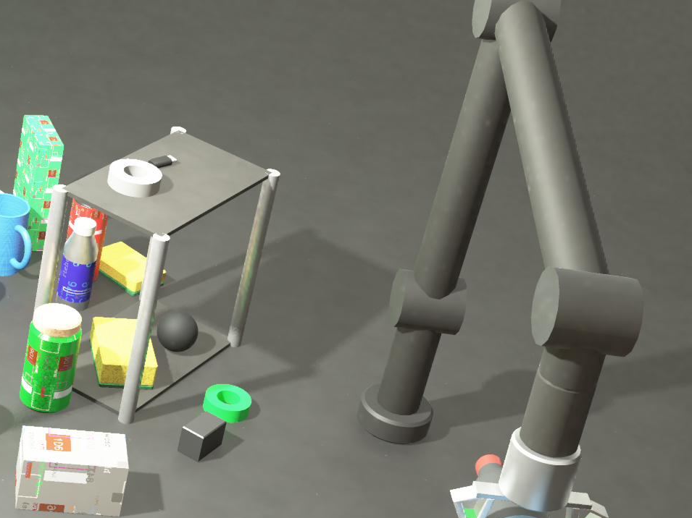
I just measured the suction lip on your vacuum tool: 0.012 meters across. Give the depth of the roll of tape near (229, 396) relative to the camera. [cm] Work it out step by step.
True size ≈ 6.0 cm
Edges: (205, 397), (249, 408)
Size in the image = √((249 - 205)² + (408 - 397)²) = 45 px
Focal length ≈ 1720 px
Depth = focal length · true size / size in the image = 1720 · 6.0 / 45 = 229.3 cm
